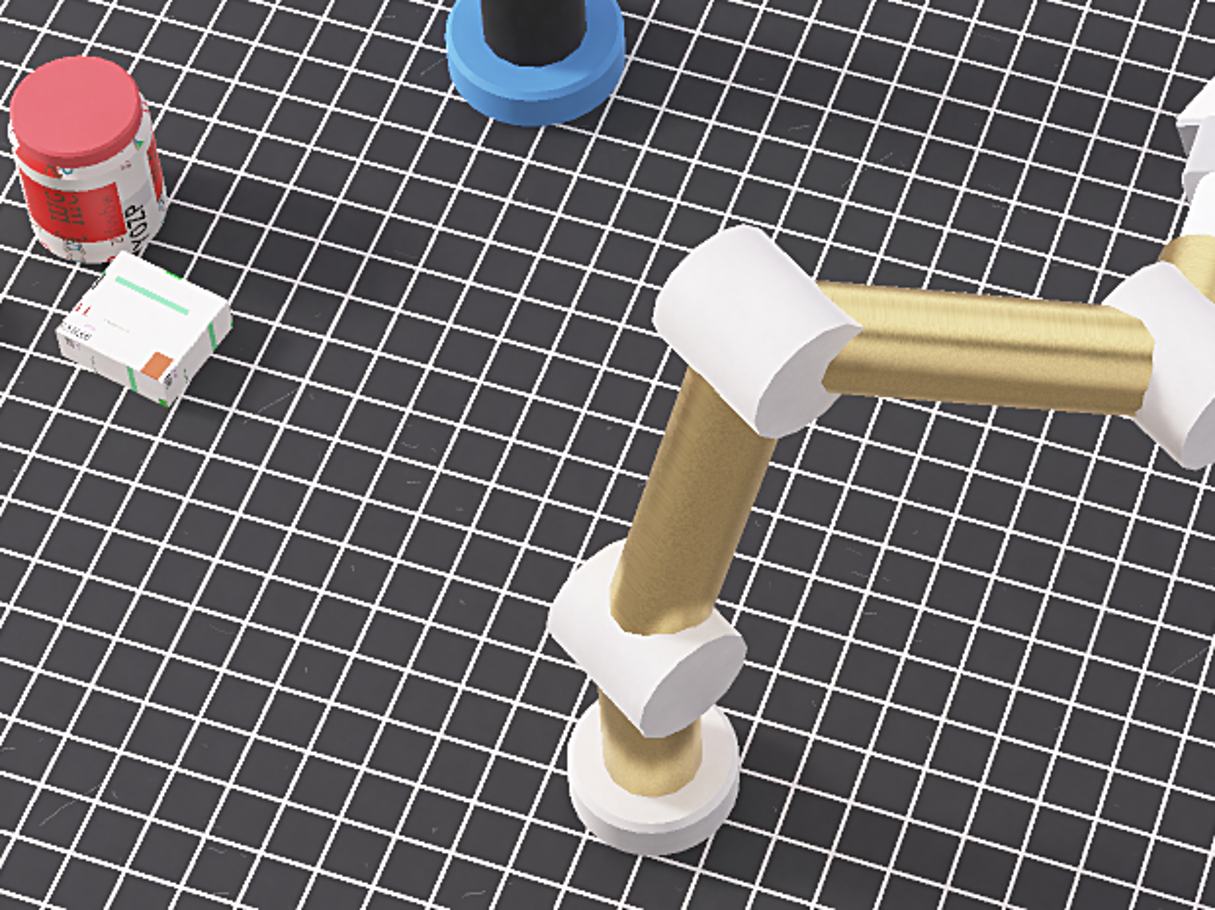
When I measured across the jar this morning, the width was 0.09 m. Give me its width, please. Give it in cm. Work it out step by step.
Real size ~ 9.0 cm, as given
Answer: 9.0 cm
